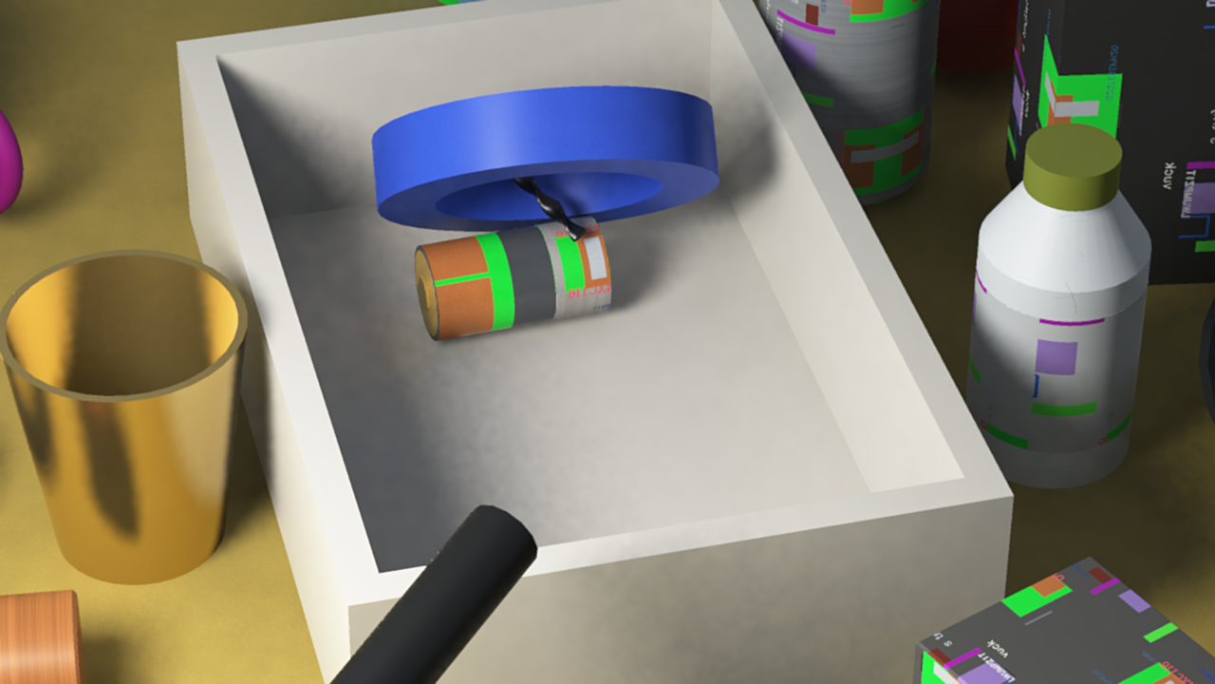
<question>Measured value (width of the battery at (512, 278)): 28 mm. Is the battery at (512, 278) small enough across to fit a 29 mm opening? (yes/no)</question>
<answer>Yes</answer>
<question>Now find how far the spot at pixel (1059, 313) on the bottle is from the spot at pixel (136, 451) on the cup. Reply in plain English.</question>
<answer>A string stretched from the spot at pixel (136, 451) on the cup to the spot at pixel (1059, 313) on the bottle would measure 252 mm.</answer>
